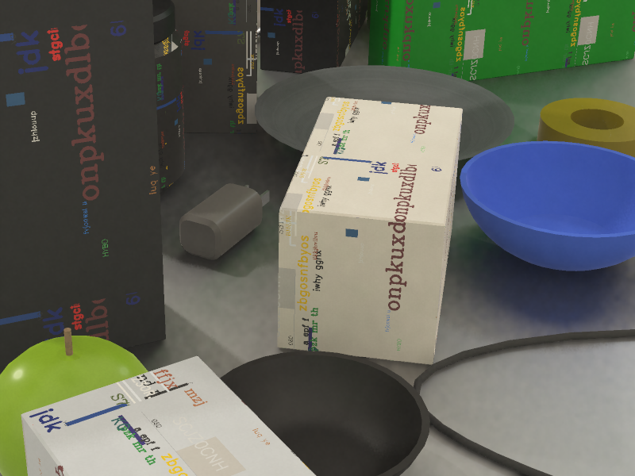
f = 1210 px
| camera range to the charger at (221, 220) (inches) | 23.5 |
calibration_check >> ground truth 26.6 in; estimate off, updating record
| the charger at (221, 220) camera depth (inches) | 26.6 |
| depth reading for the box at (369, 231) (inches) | 22.3 |
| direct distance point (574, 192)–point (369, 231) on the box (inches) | 8.6 |
